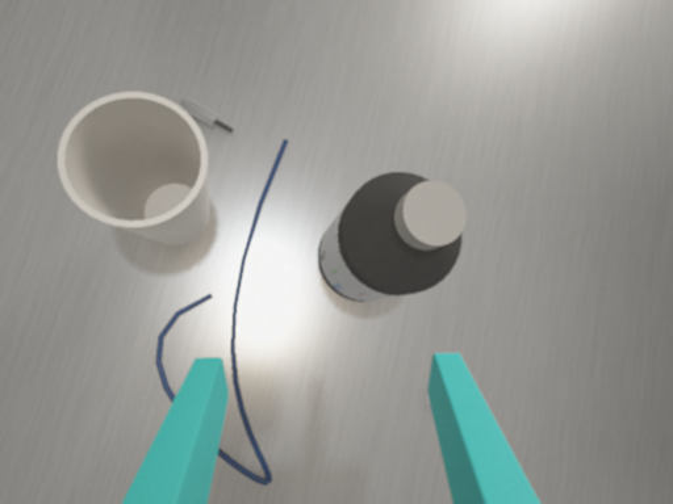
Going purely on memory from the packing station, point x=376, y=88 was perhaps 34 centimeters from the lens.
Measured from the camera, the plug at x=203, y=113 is 33.2 centimeters away.
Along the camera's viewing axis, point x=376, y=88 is 37 centimeters out.
